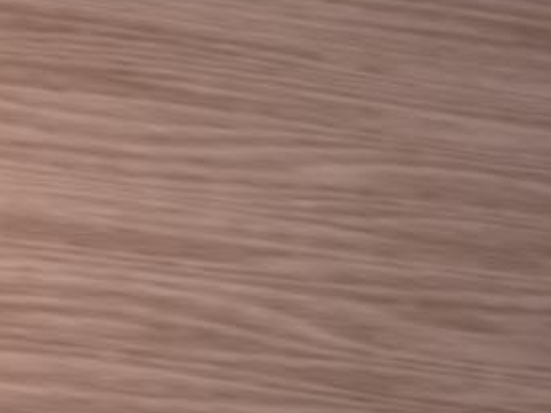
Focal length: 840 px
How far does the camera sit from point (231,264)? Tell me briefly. The range from the camera to point (231,264) is 485 millimetres.
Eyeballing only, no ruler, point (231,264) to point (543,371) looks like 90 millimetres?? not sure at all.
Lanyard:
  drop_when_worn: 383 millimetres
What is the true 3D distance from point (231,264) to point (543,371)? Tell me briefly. The straight-line distance between point (231,264) and point (543,371) is 192 millimetres.
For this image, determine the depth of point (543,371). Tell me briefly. Point (543,371) has a depth from the camera of 508 millimetres.
